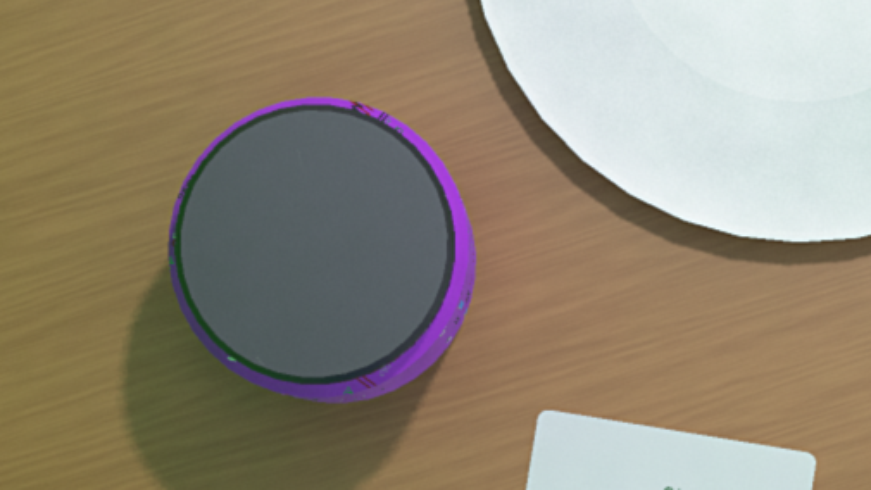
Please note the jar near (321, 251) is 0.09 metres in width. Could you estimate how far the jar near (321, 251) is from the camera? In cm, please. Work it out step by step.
True span ≈ 9.0 cm (as stated)
Endpoints: (169, 250), (475, 250)
Span in the image = 475 − 169 = 306 px
Focal length ≈ 4340 px
Distance = focal length × true span ÷ span in the image = 4340 × 9.0 ÷ 306 = 127.6 cm
